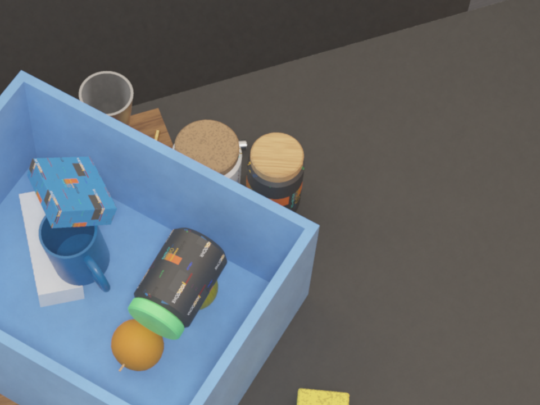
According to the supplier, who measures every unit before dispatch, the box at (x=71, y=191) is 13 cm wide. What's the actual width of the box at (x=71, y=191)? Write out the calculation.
True size = 13.0 cm (your figure)
There's nothing to calculate: the width is 13.0 cm.
